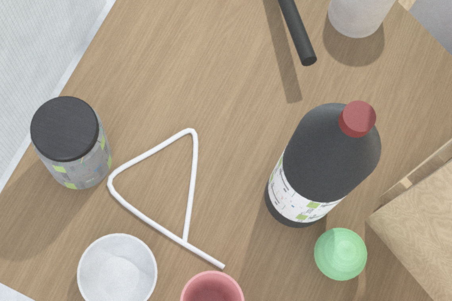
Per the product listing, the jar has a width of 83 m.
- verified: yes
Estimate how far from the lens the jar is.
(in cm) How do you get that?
83 m can't be right, so I'll go by the picture.
Real size ≈ 8.3 cm
Endpoints: (42, 161), (101, 122)
Size in pixels = √((101 − 42)² + (161 − 122)²) = 71 px
Focal length ≈ 620 px
Distance = focal length × real size / size in pixels = 620 × 8.3 / 71 = 72.5 cm
